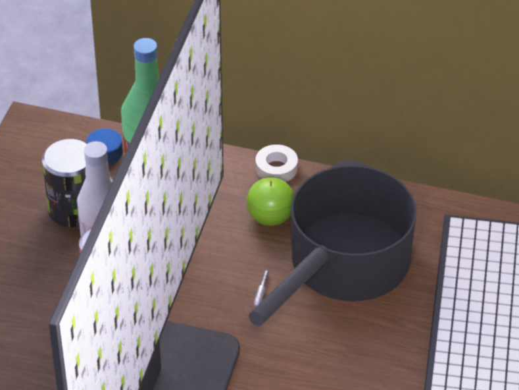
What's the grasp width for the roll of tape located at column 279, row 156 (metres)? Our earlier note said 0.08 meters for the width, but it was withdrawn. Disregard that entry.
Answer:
0.06 meters
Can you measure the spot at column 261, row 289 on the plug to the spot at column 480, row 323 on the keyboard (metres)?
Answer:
0.3 meters
